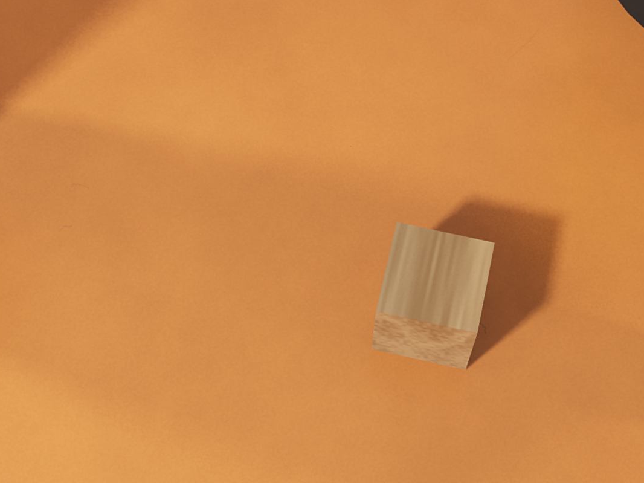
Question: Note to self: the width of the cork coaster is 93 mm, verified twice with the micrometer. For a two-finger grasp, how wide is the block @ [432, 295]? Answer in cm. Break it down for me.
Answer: Distance from the camera ≈ 30.1 cm
Edge pixels: (382, 285), (482, 306)
Span in pixels = √((482 - 382)² + (306 - 285)²) = 102 px
Focal length ≈ 1190 px
Actual span = distance from the camera · span in pixels / focal length = 30.1 · 102 / 1190 = 2.6 cm
